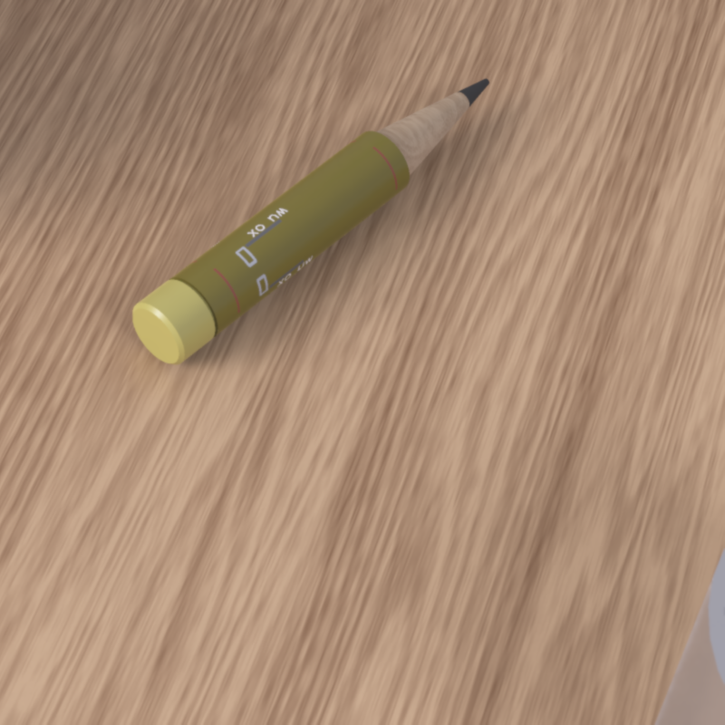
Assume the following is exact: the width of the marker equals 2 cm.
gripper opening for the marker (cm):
2
